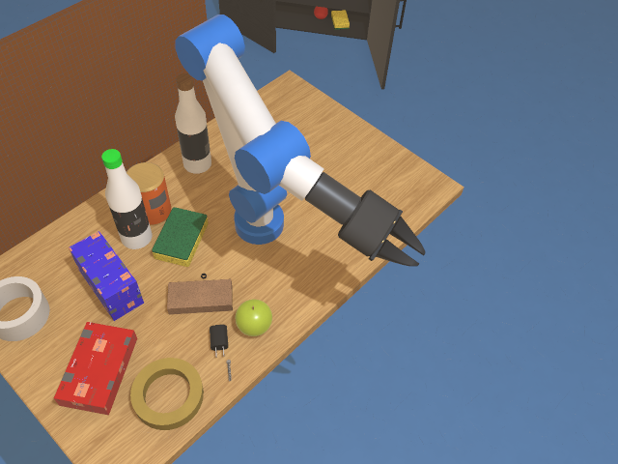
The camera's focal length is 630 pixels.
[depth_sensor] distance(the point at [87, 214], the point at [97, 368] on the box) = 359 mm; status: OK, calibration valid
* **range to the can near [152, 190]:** 1167 mm.
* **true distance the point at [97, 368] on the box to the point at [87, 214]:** 359 mm.
